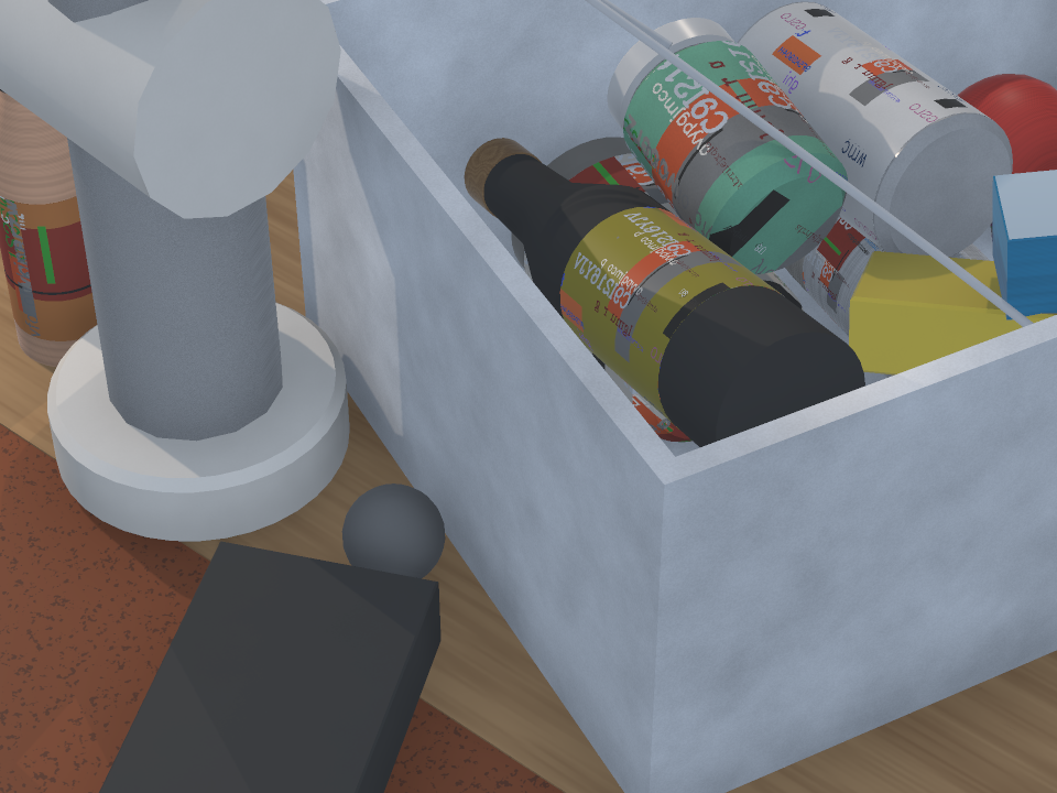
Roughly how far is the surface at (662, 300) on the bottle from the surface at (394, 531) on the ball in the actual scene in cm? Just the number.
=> 14.4
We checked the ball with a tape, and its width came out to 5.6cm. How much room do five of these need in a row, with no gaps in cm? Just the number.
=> 28
